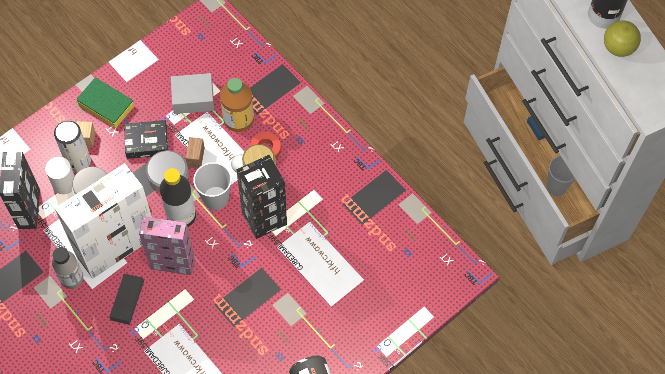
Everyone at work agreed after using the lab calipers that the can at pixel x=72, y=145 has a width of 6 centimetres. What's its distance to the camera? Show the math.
Physical span ≈ 6.0 cm (as stated)
Endpoints: (60, 150), (84, 141)
Apparent span = √((84 − 60)² + (150 − 141)²) = 26 px
Focal length ≈ 1250 px
Distance from the camera = focal length × physical span ÷ apparent span = 1250 × 6.0 ÷ 26 = 288.5 cm
